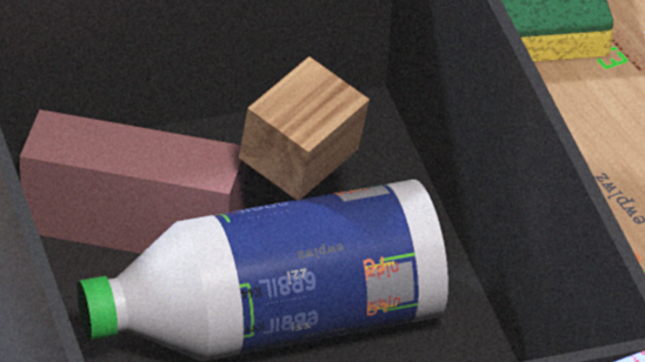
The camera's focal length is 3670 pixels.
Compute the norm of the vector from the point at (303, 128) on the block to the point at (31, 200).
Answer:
0.16 meters
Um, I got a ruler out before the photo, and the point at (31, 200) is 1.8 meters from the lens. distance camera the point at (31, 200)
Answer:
1.8 meters
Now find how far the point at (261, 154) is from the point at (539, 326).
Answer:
0.16 meters
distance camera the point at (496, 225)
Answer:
1.76 meters
